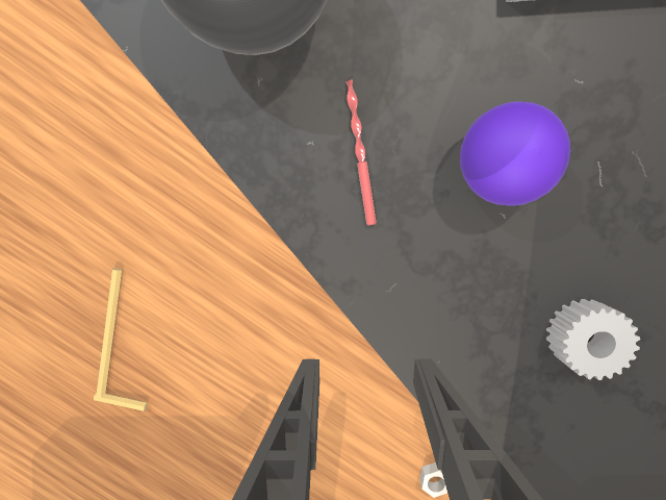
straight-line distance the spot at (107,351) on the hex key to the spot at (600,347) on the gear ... 9 inches
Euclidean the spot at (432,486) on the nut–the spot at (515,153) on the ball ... 6 inches
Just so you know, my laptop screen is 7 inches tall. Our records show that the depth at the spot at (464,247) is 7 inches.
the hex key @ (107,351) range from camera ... 7 inches
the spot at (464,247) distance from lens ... 7 inches
